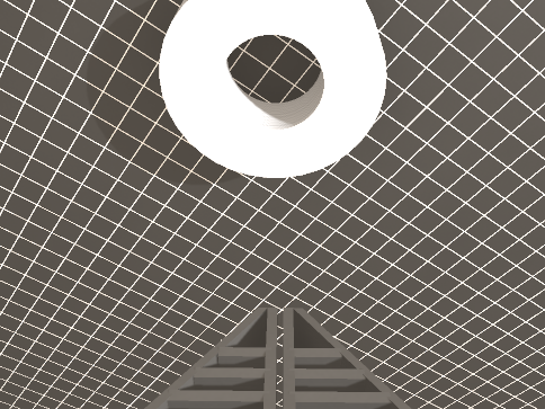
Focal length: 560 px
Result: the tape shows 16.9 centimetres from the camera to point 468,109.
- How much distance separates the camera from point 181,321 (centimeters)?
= 23.4
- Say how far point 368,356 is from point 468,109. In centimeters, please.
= 12.2
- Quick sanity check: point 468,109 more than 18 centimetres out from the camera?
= Nope
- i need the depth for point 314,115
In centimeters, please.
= 15.4
